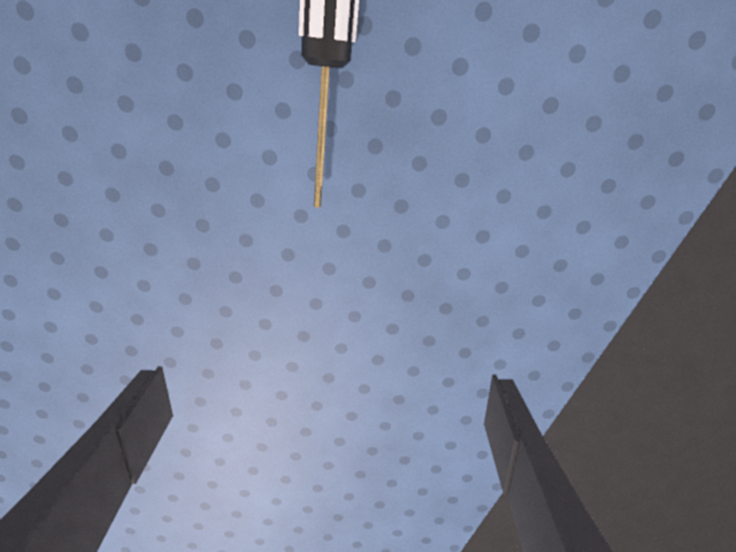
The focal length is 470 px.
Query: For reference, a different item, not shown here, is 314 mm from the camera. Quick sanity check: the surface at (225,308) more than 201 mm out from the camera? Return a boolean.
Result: True
